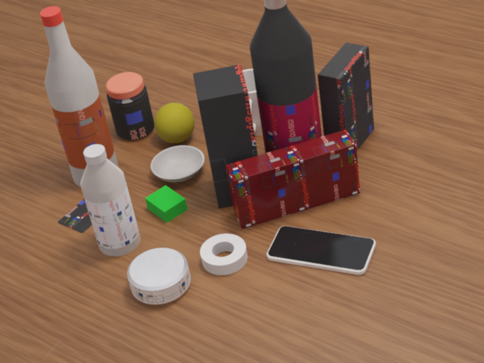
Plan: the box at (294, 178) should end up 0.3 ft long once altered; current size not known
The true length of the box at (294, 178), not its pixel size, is 0.6 ft.
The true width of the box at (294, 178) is 0.3 ft.
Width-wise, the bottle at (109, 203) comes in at 0.2 ft.
